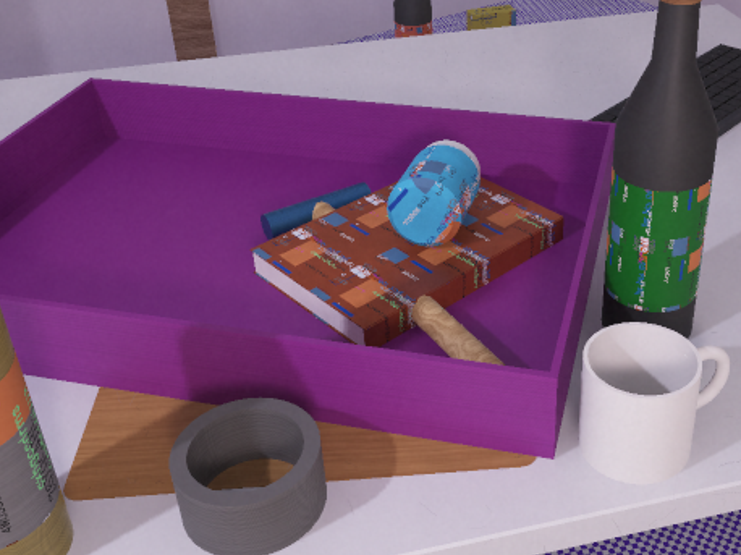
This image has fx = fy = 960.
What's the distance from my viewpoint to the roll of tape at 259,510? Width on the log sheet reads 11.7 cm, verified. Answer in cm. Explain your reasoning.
Physical size = 11.7 cm (from the question)
Edge pixels: (177, 495), (322, 460)
Apparent size = √((322 - 177)² + (495 - 460)²) = 149 px
Depth = focal length · physical size / apparent size = 960 · 11.7 / 149 = 75.4 cm
